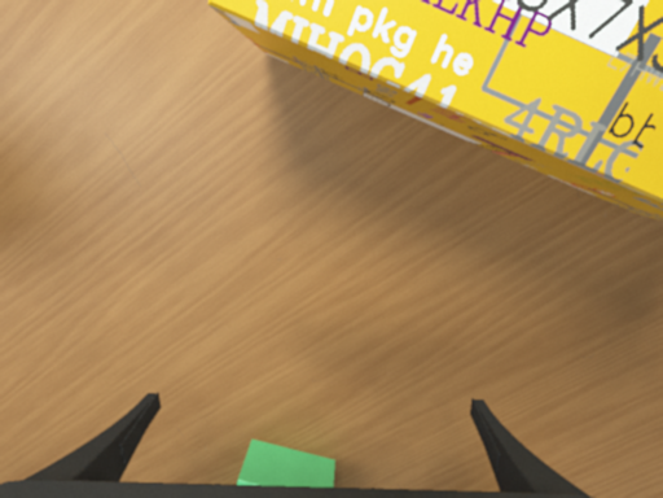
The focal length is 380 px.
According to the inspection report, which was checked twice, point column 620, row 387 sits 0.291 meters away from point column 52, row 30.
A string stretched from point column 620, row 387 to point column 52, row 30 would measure 0.291 meters.
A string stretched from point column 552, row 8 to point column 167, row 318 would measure 0.185 meters.
